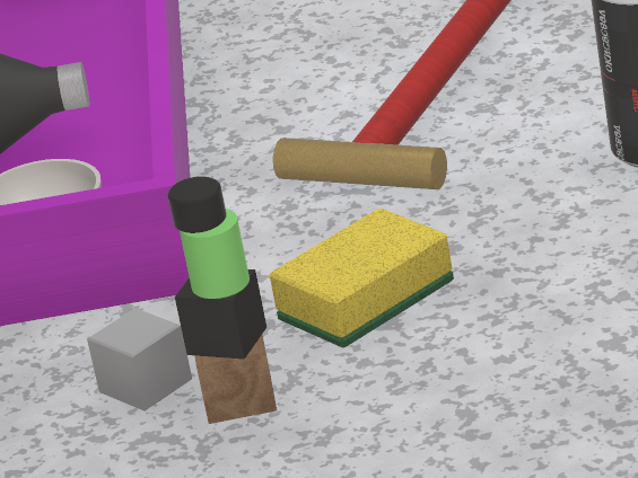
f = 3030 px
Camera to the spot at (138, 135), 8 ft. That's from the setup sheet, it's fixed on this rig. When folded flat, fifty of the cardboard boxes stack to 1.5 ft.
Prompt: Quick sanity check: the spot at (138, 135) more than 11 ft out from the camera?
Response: No

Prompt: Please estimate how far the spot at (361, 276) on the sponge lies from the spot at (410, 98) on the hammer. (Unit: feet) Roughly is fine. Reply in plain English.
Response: Straight line: 1 ft.

